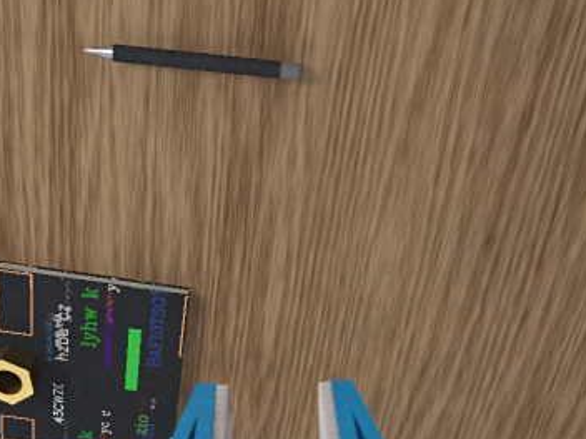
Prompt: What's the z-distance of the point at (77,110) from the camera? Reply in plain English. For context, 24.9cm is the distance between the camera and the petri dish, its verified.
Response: The camera depth at the point at (77,110) is 39.7cm.

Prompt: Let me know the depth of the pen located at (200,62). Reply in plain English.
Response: The camera sees the pen located at (200,62) at a depth of 37.7cm.

